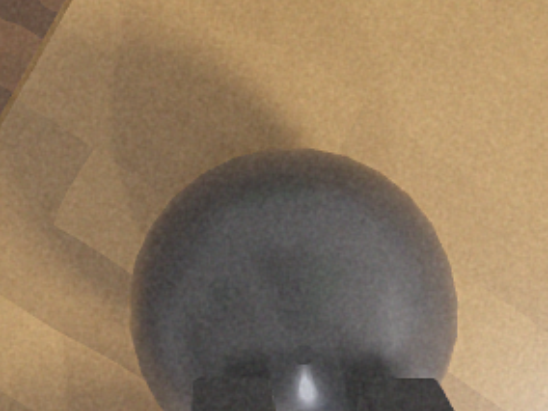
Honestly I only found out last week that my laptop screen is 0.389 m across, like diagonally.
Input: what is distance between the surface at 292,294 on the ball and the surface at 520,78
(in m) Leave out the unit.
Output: 0.083
